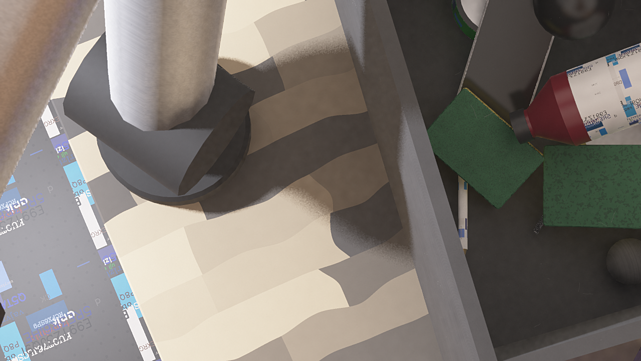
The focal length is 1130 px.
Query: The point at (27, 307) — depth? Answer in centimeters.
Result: About 176.1cm.
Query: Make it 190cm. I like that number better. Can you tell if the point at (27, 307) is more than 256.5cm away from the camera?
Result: Nope.
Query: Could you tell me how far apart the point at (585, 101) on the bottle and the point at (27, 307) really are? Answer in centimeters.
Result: About 108.3cm.
